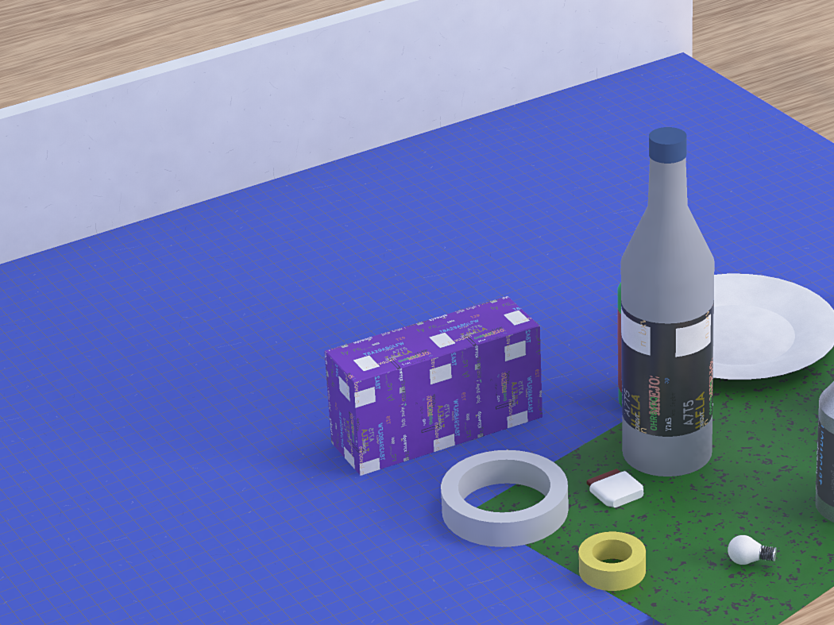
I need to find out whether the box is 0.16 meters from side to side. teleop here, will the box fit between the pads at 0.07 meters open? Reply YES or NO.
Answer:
NO
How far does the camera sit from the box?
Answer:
around 2.24 meters
